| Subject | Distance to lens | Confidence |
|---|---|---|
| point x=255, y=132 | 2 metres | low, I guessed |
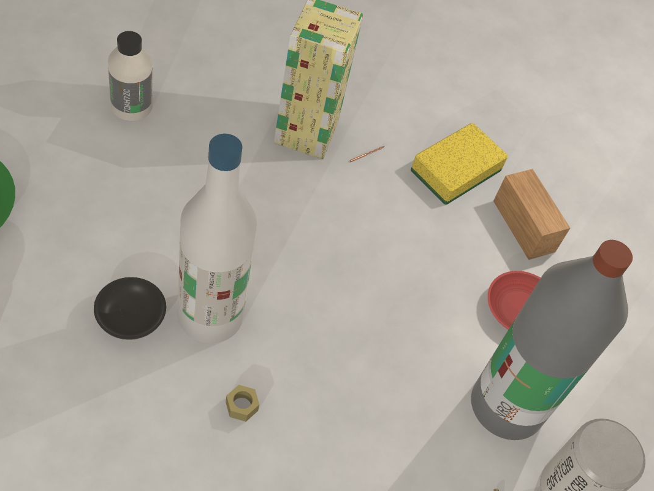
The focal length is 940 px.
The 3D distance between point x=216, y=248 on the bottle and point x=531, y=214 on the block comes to 0.448 metres.
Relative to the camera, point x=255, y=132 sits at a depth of 1.256 metres.
